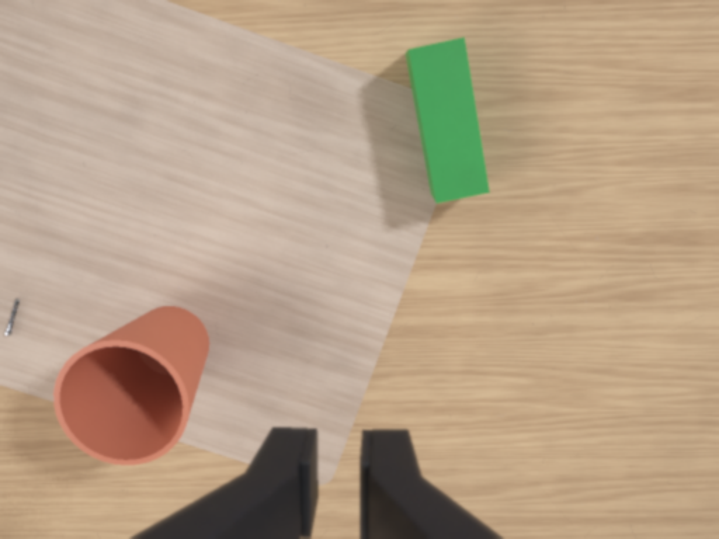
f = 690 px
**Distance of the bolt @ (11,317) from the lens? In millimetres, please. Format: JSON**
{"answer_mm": 426}

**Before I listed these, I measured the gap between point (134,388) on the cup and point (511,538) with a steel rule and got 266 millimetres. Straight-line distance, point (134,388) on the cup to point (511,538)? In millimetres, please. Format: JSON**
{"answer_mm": 266}

